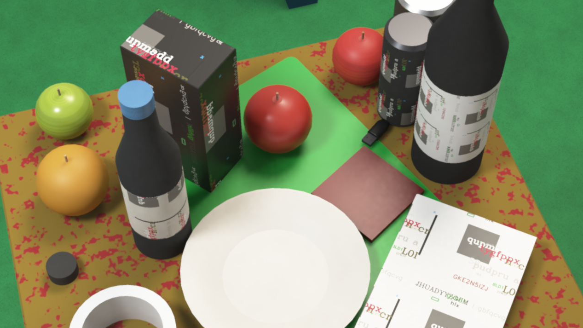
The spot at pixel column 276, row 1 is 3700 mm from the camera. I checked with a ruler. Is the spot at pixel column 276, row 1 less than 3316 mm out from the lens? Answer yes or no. no
